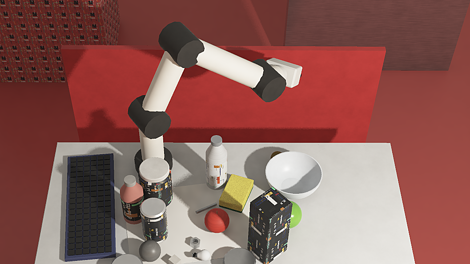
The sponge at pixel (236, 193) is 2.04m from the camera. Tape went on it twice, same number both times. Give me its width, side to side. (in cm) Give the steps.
Distance from the camera = 204.0 cm (given)
Endpoints: (224, 188), (247, 198)
Apparent span = sqrt((247 - 224)^2 + (198 - 188)^2) = 25 px
Focal length ≈ 750 px
Real span = distance from the camera * apparent span / focal length = 204.0 * 25 / 750 = 6.8 cm
